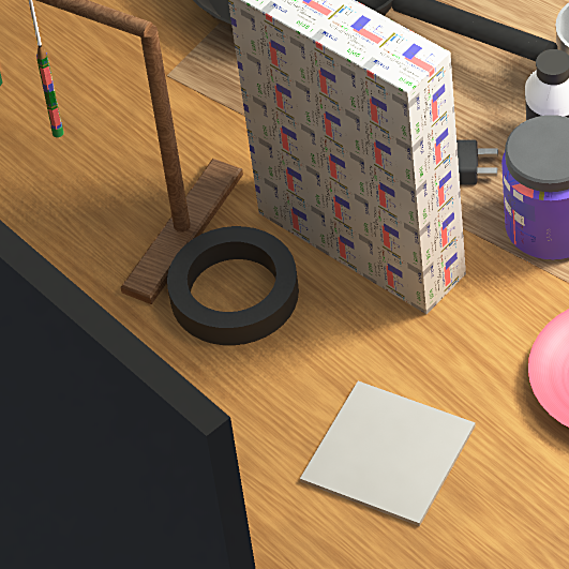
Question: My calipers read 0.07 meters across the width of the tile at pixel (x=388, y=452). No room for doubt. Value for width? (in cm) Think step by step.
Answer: True size ≈ 7.0 cm (given)
There's nothing to calculate: the width is 7.0 cm.
